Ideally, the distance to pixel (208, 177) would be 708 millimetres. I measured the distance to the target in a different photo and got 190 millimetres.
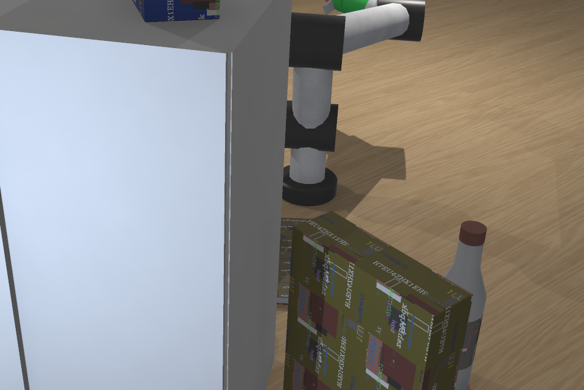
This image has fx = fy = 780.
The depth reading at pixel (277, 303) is 1146 millimetres.
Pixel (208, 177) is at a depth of 609 millimetres.
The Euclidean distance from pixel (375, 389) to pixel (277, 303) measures 371 millimetres.
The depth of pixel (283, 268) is 1205 millimetres.
